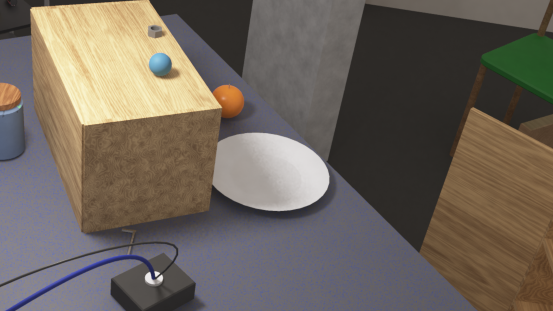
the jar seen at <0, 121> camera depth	142 cm
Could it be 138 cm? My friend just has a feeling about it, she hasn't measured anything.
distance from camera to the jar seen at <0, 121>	142 cm
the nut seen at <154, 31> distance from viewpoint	147 cm
